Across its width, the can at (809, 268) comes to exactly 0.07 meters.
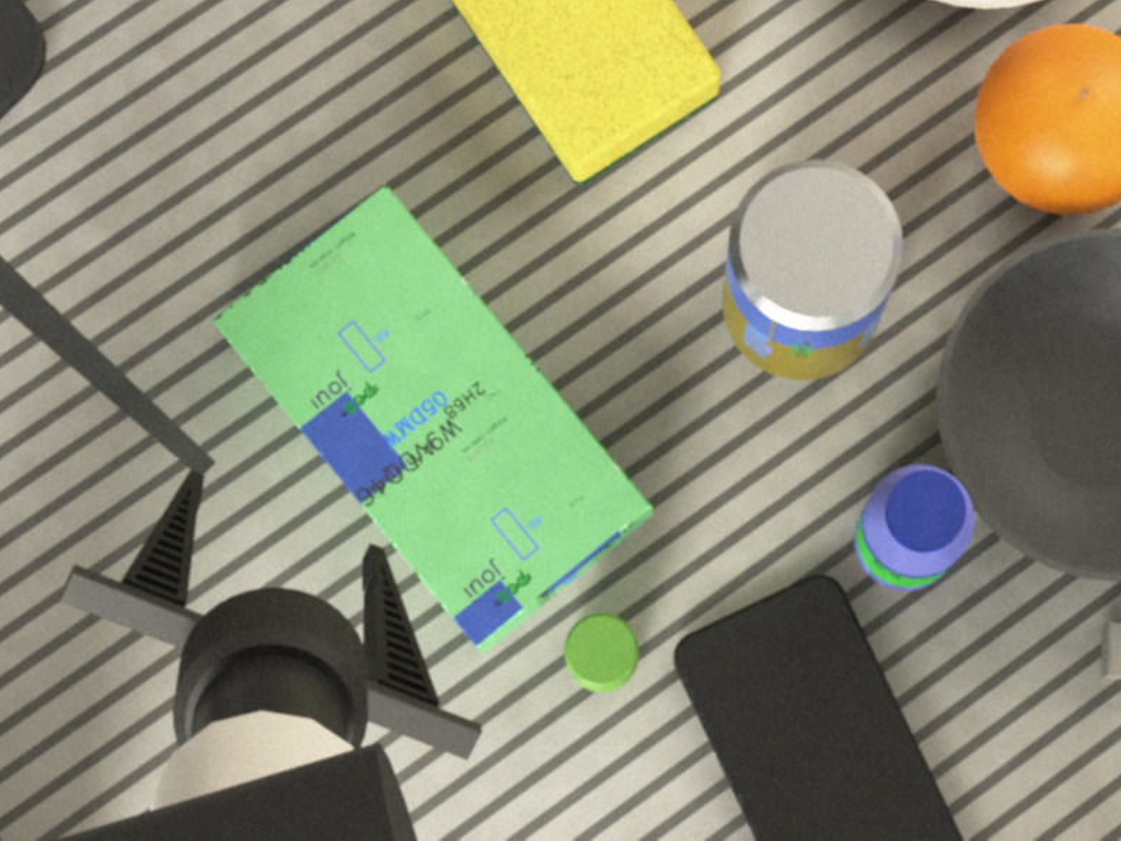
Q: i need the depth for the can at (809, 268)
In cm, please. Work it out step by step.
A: Actual size: about 7.0 cm (given)
Edges: (726, 260), (895, 279)
Size in the image = sqrt((895 - 726)^2 + (279 - 260)^2) = 170 px
Focal length: about 2920 px
Depth = focal length * actual size / size in the image = 2920 * 7.0 / 170 = 120.2 cm
